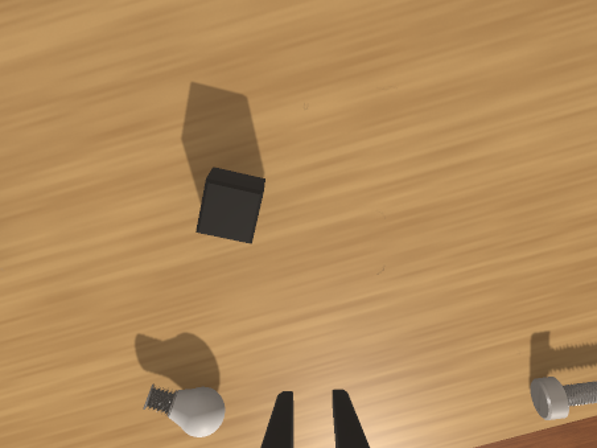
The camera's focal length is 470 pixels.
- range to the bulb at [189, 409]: 8.4 inches.
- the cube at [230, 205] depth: 7 inches.
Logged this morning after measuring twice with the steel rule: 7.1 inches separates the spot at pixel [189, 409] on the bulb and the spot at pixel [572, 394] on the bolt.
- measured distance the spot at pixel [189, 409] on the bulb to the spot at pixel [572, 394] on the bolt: 7.1 inches.
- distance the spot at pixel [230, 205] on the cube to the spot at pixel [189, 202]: 1.2 inches.
